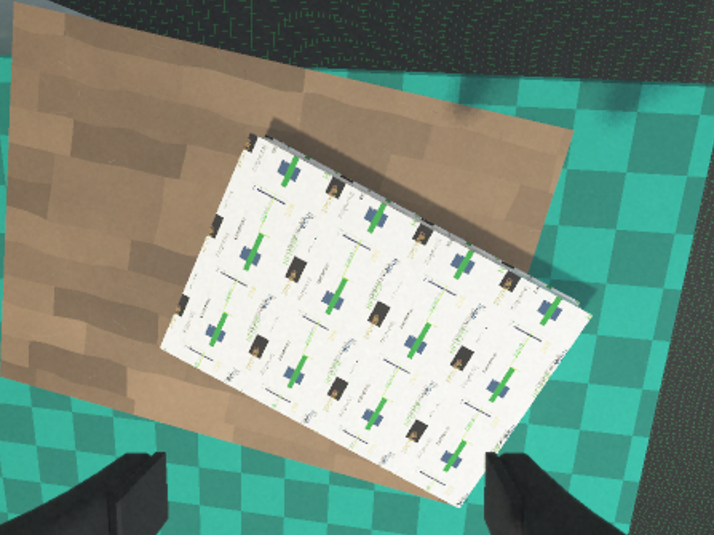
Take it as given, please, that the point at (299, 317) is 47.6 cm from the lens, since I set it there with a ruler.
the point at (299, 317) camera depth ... 47.6 cm
